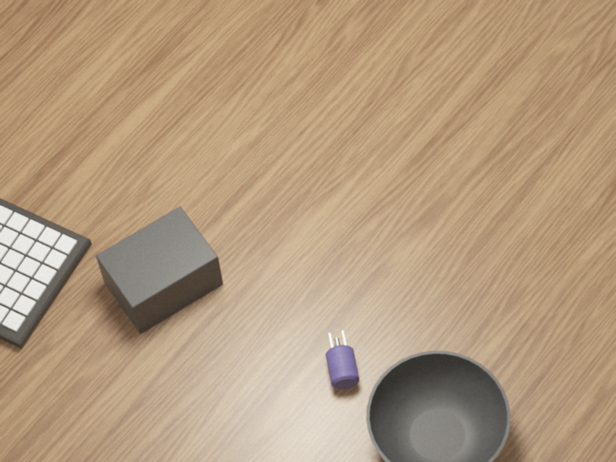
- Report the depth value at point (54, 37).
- about 1.9 meters
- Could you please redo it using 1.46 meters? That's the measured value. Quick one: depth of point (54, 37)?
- 1.46 meters
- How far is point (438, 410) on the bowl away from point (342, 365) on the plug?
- about 0.08 meters
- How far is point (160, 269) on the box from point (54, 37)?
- about 0.27 meters
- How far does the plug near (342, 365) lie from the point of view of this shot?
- about 1.28 meters
